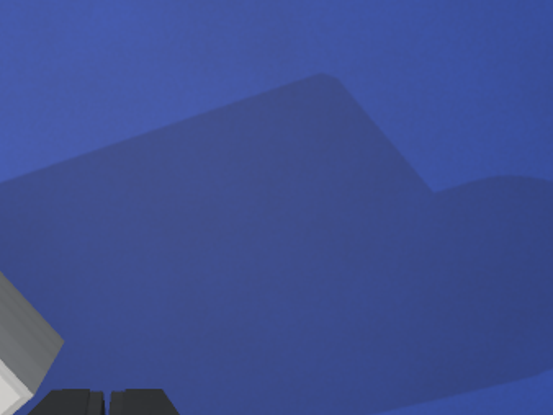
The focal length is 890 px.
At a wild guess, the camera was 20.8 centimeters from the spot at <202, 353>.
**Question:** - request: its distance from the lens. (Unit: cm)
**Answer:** The distance between the lens and the spot at <202, 353> is 16.2 centimeters.

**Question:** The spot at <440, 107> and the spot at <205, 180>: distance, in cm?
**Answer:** The vector from the spot at <440, 107> to the spot at <205, 180> has a length of 4.3 centimeters.

